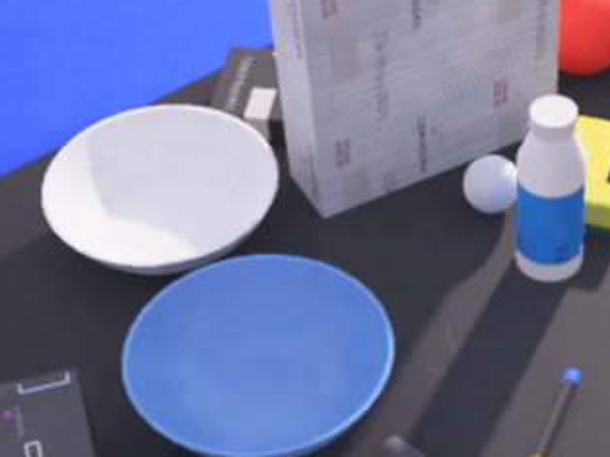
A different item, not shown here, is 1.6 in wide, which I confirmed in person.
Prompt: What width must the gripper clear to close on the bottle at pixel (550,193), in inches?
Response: 1.7 in

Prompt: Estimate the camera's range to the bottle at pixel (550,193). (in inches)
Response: 43.1 in

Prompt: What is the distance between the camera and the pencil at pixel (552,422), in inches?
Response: 42.1 in

